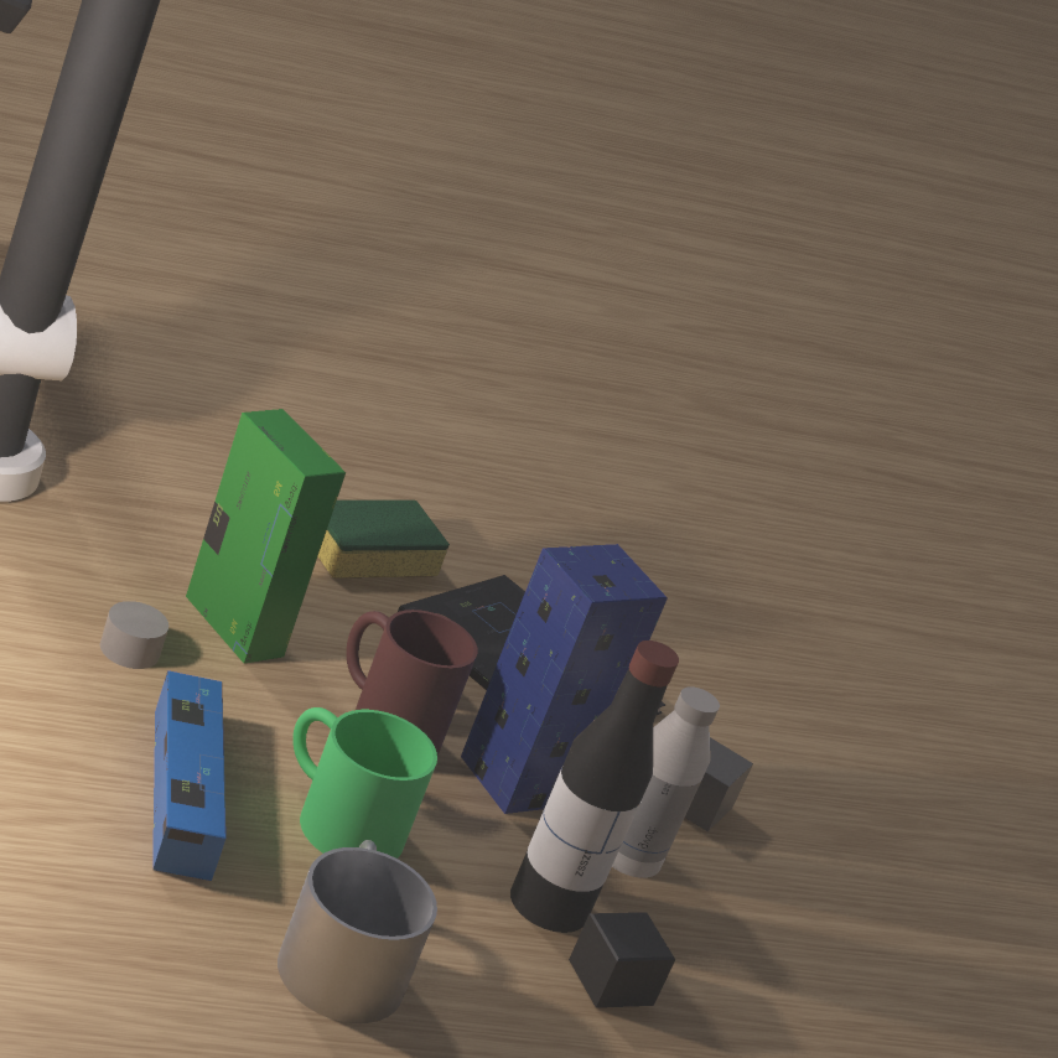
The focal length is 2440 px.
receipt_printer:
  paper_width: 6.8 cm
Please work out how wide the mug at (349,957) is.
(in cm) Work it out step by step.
Distance from the camera: about 160.4 cm
Opposite edges: (295, 907), (419, 957)
Size in the image = sqrt((419 - 295)^2 + (957 - 907)^2) = 134 px
True size = distance from the camera * size in the image / focal length = 160.4 * 134 / 2440 = 8.8 cm
